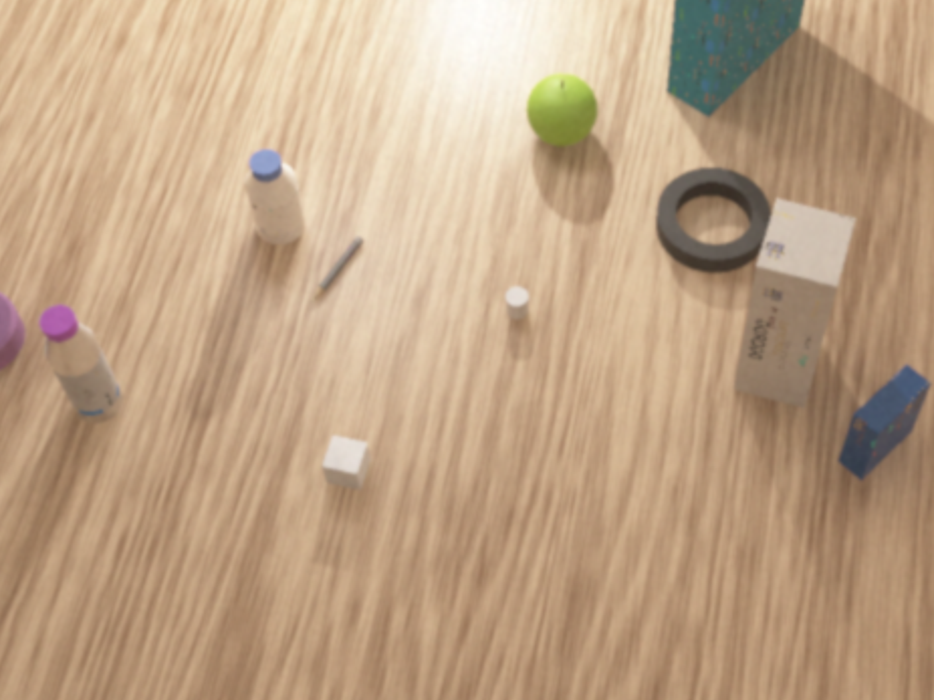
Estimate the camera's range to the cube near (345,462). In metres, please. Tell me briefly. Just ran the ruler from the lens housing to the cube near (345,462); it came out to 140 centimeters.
The scene depth at the cube near (345,462) is 1.4 meters.
